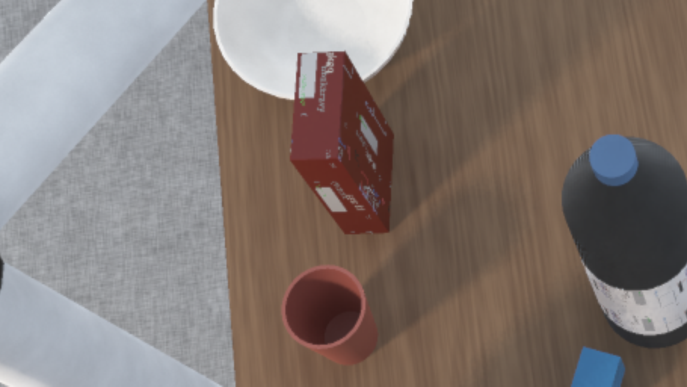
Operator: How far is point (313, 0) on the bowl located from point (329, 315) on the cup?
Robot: About 0.29 meters.
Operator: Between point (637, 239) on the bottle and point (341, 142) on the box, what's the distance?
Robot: About 0.27 meters.
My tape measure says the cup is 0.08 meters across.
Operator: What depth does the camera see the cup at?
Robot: About 1.51 meters.
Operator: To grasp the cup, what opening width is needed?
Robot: 0.08 meters.
